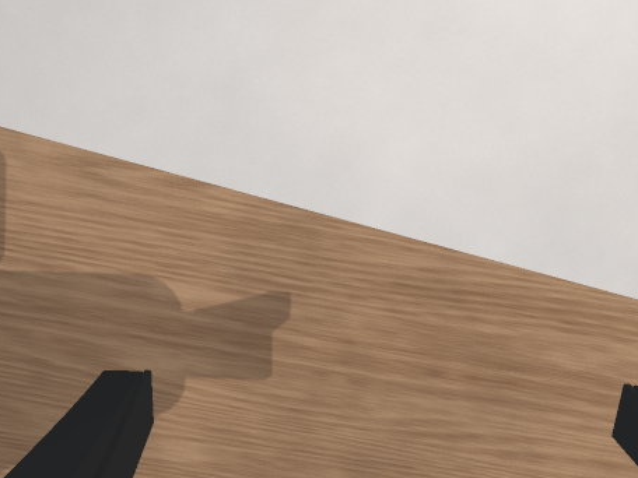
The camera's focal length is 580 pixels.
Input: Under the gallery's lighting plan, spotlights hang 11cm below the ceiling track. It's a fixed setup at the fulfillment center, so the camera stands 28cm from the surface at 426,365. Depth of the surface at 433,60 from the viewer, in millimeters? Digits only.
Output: 241
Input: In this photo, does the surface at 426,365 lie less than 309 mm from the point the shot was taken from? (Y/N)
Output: Y
